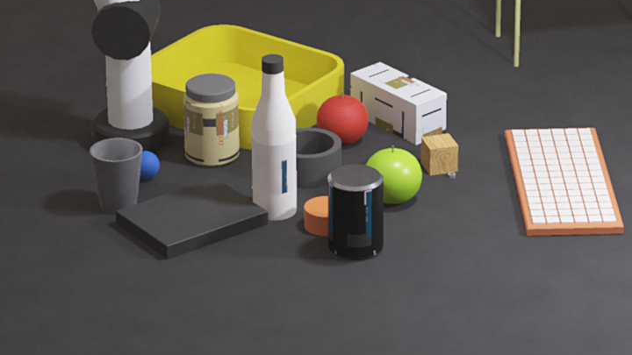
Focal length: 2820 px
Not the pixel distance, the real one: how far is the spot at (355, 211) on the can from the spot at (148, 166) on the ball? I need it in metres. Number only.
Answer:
0.37
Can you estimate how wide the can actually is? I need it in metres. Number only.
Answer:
0.07
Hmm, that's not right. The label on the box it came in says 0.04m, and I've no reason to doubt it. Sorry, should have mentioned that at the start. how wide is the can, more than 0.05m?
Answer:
No
